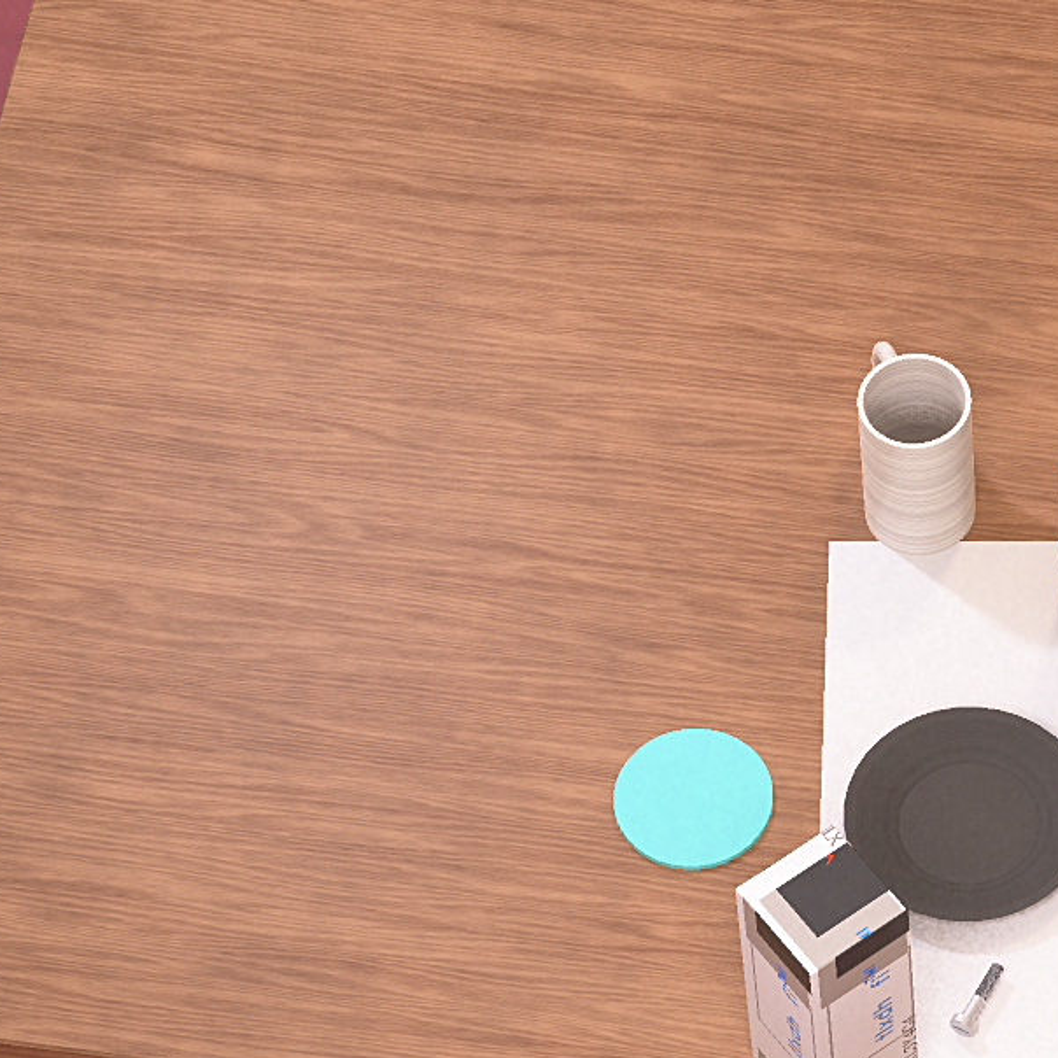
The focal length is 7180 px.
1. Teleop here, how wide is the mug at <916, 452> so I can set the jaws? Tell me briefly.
Around 0.06 metres, I'd say.
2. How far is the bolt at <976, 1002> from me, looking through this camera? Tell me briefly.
4.03 metres from the camera.
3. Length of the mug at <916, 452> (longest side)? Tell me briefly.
Looks like 0.12 metres.
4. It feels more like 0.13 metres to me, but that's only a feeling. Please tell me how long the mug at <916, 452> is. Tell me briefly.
Roughly 0.12 metres.
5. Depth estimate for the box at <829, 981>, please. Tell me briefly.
Around 3.86 metres.
